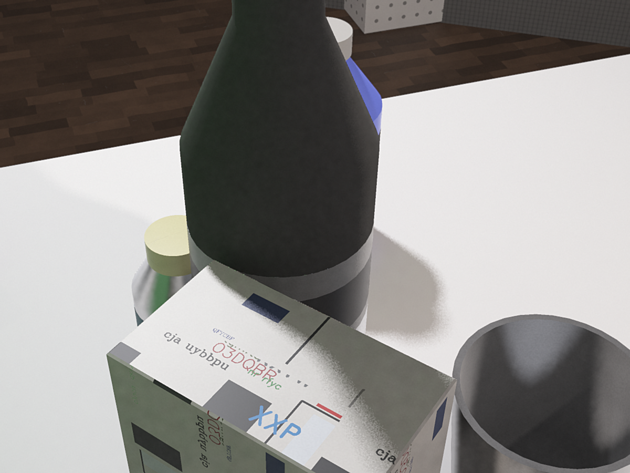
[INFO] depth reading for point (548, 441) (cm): 41.5
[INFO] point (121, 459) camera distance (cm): 45.4
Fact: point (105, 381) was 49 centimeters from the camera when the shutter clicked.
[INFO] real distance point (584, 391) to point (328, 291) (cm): 12.5
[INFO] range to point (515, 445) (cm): 42
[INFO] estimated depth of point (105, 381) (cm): 49
